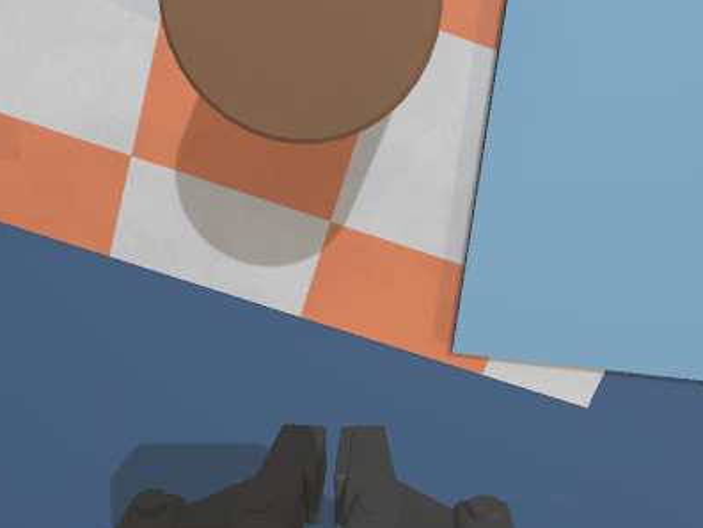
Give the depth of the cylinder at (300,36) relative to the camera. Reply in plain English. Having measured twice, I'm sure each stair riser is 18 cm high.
11 cm or so.
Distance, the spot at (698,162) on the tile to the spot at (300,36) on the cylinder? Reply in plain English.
roughly 10.9 cm
